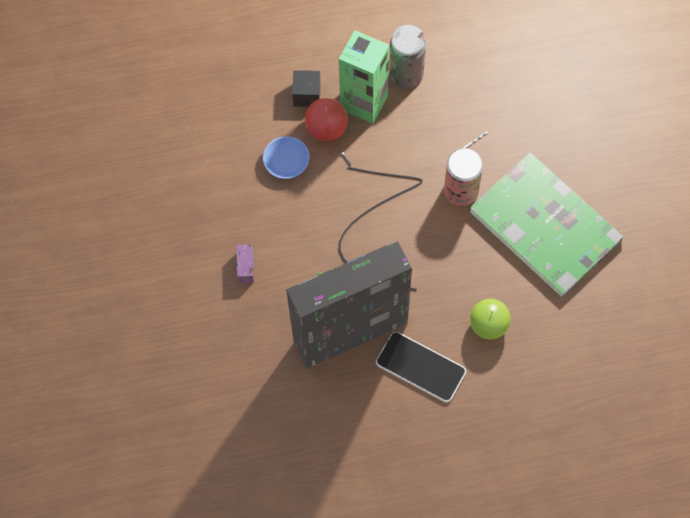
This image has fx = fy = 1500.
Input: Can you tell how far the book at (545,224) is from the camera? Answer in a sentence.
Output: The range from the camera to the book at (545,224) is 2.77 m.
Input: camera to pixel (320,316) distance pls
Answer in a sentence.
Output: Pixel (320,316) sits 2.48 m from the camera.
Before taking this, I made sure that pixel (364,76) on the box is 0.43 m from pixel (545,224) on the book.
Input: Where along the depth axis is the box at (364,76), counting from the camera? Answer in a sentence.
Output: The distance between the lens and the box at (364,76) is 2.7 m.
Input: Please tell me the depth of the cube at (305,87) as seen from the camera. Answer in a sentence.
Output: The distance from the camera to the cube at (305,87) is 2.83 m.
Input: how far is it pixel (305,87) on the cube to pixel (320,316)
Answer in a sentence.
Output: A straight line from pixel (305,87) on the cube to pixel (320,316) would be 0.56 m long.
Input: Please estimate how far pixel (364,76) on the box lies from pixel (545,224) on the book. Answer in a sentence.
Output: Measured in 3D, the distance from pixel (364,76) on the box to pixel (545,224) on the book is 0.43 m.
